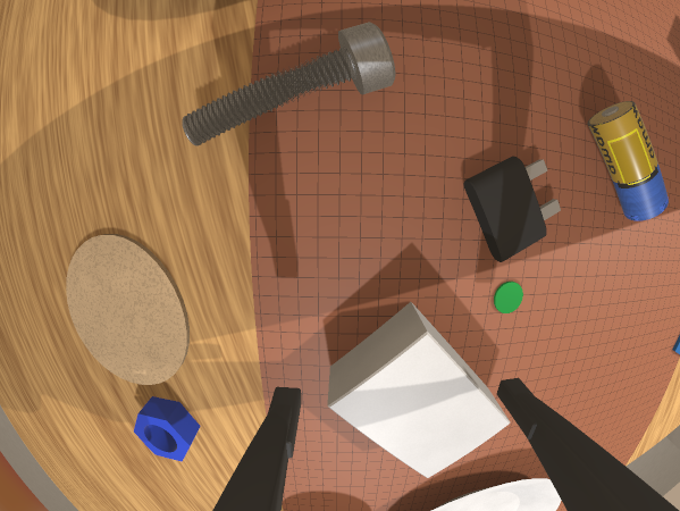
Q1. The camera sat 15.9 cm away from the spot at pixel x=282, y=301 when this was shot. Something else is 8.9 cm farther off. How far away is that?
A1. 24.8 cm.

